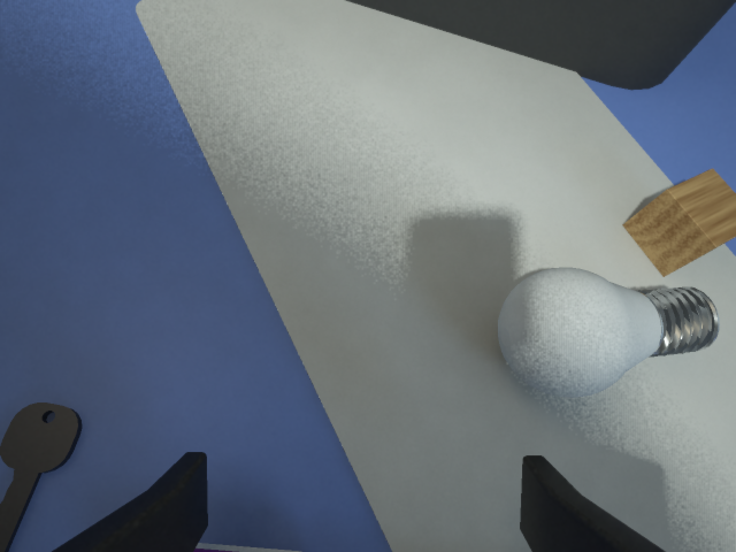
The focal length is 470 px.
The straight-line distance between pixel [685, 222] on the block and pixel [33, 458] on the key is 260 mm.
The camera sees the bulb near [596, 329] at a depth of 148 mm.
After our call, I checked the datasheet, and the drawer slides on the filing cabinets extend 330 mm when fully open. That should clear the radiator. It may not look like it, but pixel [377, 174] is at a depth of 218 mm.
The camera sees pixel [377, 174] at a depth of 218 mm.
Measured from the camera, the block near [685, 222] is 198 mm away.
